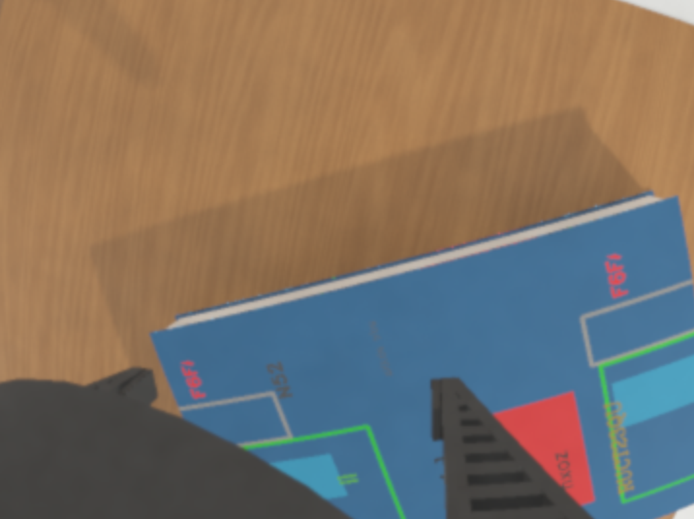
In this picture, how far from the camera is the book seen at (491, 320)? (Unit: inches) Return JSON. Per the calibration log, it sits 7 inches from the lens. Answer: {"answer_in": 7}
